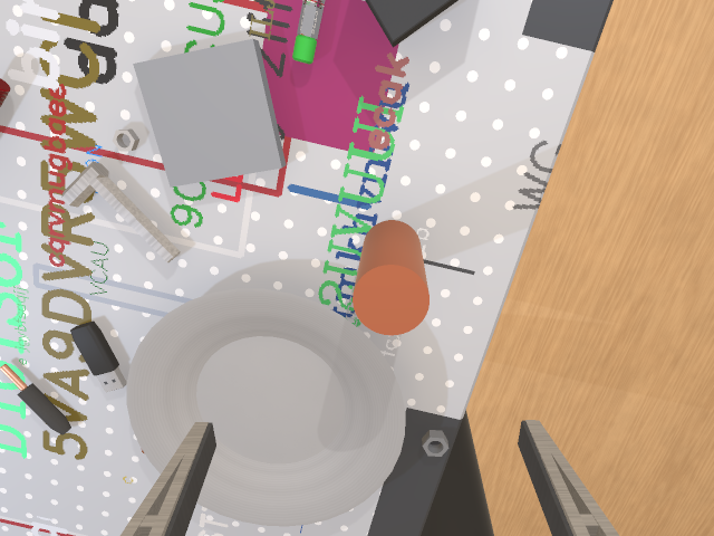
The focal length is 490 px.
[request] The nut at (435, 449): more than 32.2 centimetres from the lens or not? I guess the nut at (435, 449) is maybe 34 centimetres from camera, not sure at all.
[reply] No
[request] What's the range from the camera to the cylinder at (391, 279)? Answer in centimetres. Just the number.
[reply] 18
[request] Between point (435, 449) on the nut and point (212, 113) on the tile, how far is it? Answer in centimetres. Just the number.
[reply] 21.3
